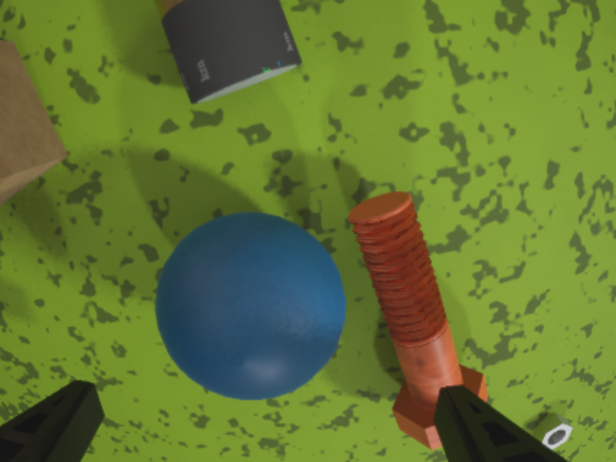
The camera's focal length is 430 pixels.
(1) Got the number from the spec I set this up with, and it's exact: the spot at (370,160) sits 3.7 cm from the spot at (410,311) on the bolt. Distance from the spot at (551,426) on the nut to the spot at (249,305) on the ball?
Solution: 12.7 cm
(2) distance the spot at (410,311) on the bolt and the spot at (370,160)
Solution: 3.7 cm
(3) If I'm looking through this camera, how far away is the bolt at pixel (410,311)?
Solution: 9.6 cm
